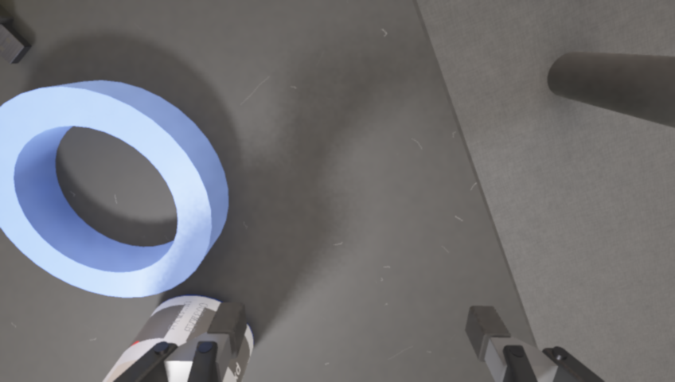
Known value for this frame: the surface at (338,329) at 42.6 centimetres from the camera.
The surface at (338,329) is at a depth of 42.6 centimetres.
